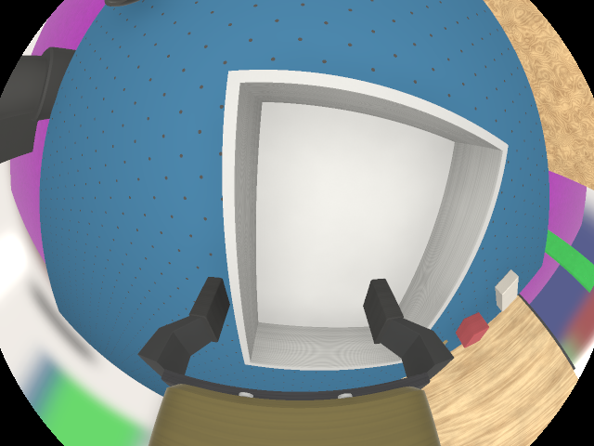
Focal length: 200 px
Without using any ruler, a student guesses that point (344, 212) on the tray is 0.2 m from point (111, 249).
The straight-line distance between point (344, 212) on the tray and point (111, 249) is 0.211 m.
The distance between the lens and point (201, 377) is 0.239 m.
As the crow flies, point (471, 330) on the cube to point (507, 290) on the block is 0.065 m.
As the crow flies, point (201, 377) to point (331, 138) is 0.378 m.
